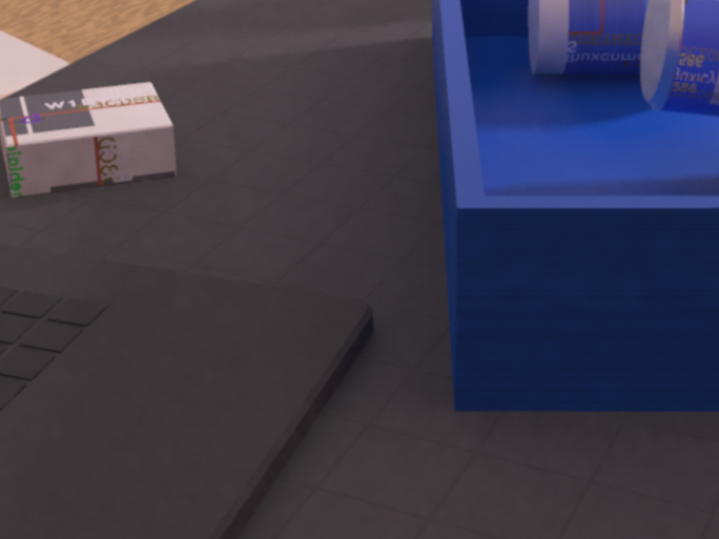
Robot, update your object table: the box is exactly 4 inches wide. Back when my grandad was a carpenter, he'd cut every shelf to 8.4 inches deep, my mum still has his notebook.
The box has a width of 4 inches.
